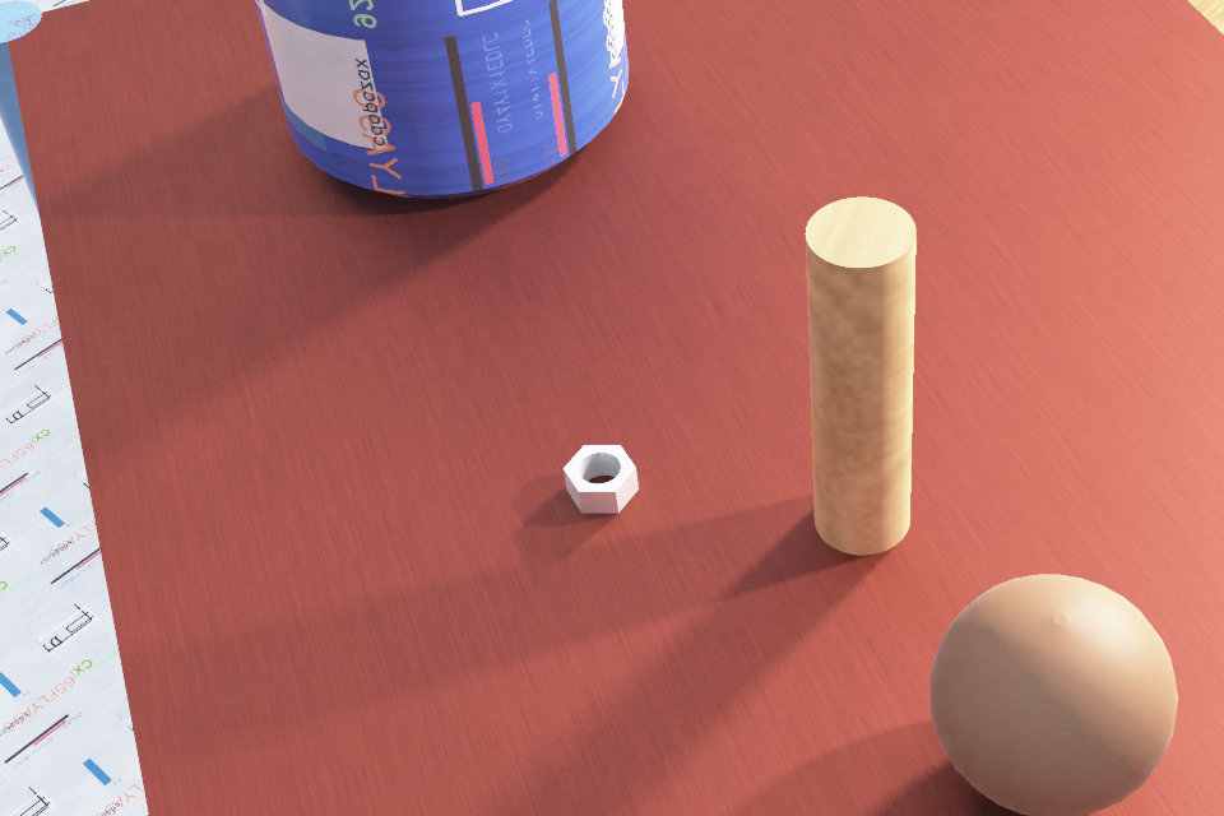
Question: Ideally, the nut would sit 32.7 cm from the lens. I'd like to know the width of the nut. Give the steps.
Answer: Depth ≈ 38.4 cm
Edges: (565, 479), (636, 479)
Apparent span = 636 - 565 = 71 px
Focal length ≈ 1910 px
True span = depth × apparent span / focal length = 38.4 × 71 / 1910 = 1.4 cm
